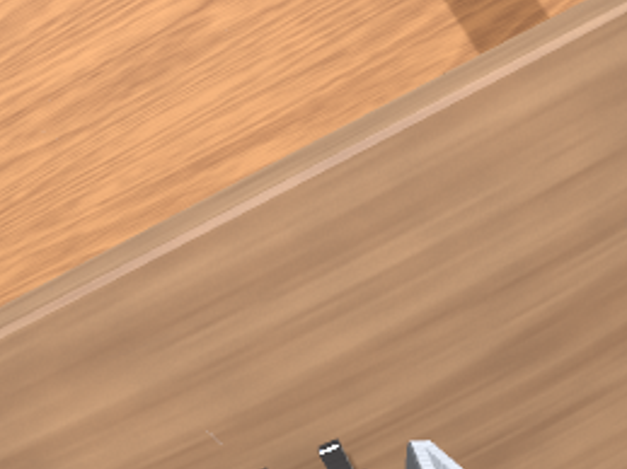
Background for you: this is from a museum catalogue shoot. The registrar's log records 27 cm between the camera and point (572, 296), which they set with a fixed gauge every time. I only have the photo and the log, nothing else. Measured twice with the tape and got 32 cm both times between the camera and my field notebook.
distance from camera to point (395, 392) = 27 cm.
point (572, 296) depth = 27 cm.
